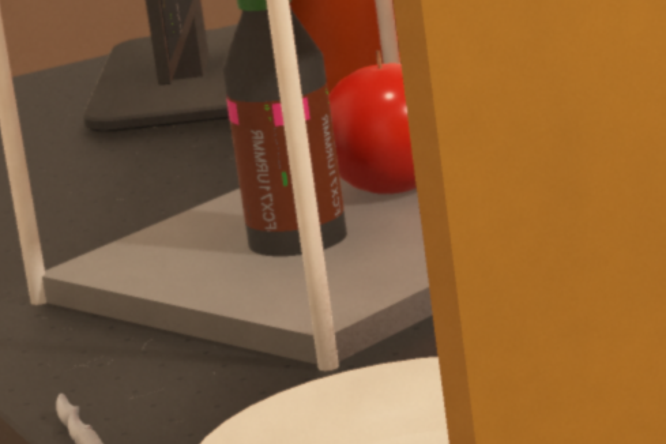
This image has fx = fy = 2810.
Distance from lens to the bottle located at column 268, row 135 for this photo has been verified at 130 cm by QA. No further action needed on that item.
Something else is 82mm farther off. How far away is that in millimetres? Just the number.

1382

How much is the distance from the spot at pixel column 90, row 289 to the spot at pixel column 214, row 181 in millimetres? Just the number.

193

